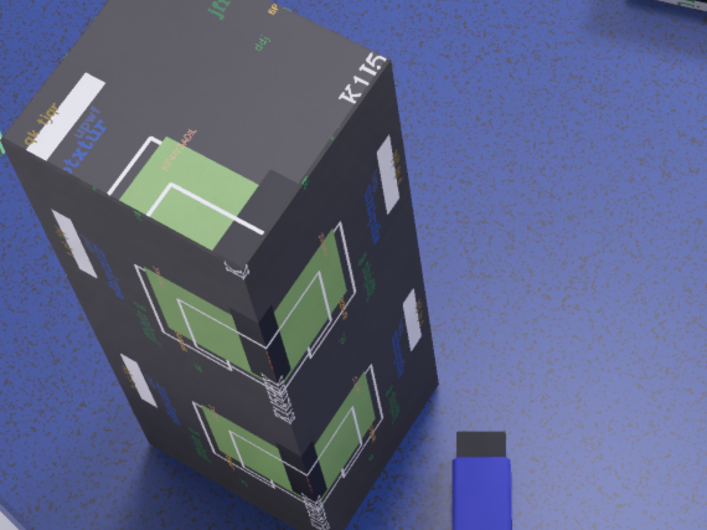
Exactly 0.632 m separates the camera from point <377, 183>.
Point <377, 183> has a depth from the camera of 0.632 m.
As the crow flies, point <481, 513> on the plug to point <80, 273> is 0.189 m.
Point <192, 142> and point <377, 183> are 0.07 m apart.
